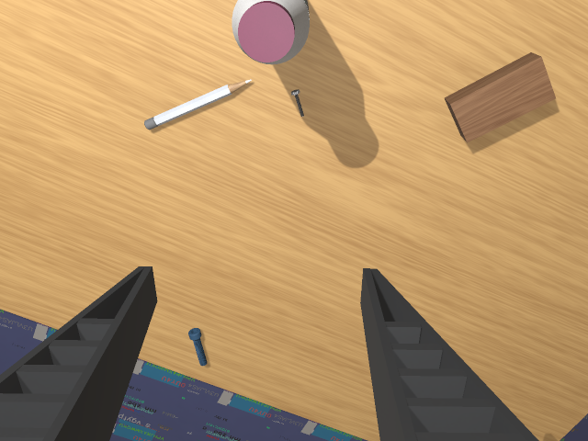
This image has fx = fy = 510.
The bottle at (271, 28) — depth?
About 27.1 cm.

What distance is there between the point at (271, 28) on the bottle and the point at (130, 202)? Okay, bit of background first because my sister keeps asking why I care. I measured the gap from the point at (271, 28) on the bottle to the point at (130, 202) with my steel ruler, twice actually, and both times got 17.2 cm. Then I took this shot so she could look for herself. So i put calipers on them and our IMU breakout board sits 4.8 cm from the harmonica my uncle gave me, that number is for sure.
17.2 cm.

